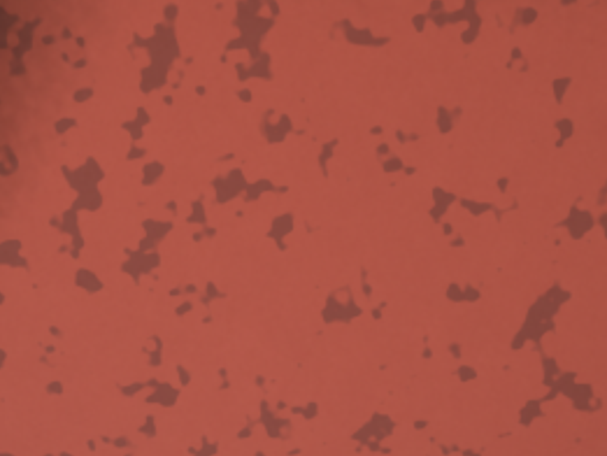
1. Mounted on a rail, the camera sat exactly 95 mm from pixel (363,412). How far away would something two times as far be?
190 mm
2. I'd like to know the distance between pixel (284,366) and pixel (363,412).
About 10 mm
